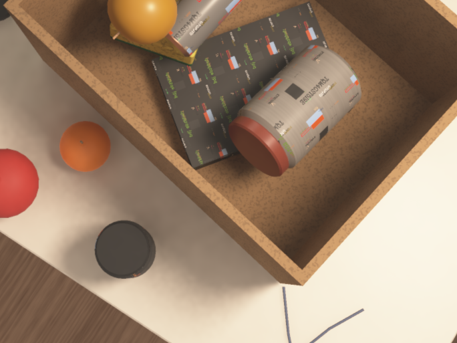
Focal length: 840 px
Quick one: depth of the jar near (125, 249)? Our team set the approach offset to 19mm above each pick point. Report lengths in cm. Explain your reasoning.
Actual span ≈ 6.7 cm
Opposite edges: (95, 249), (155, 249)
Apparent span = 155 - 95 = 60 px
Distance = focal length * actual span / apparent span = 840 * 6.7 / 60 = 93.8 cm
